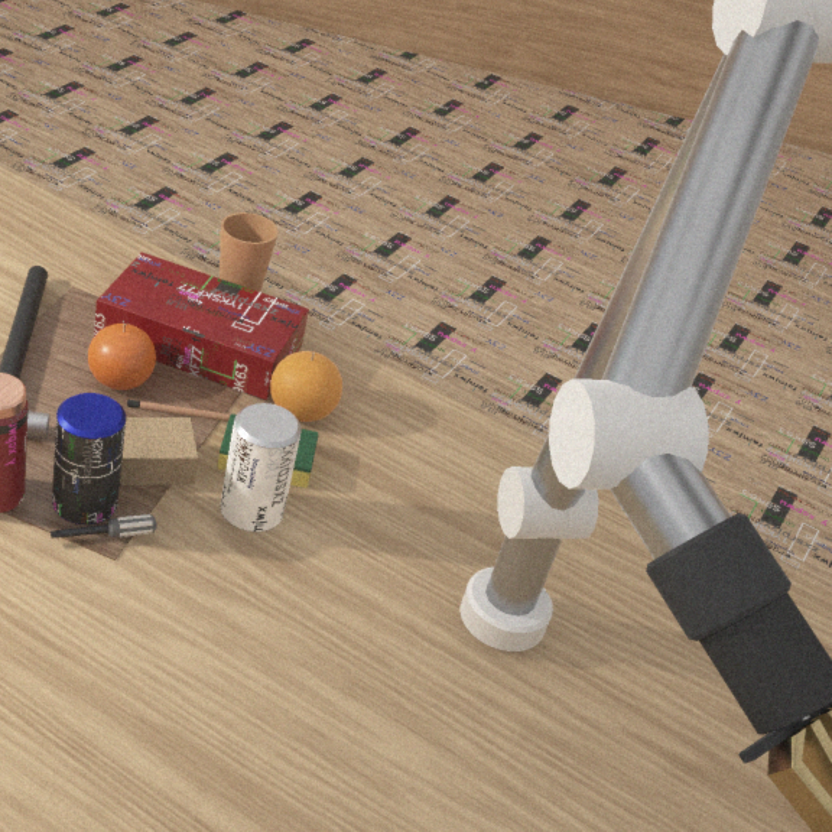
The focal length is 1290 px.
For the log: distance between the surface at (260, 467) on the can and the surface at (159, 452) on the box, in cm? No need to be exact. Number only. 13
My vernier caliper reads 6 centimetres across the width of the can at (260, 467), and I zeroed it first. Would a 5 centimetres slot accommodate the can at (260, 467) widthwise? Nope.
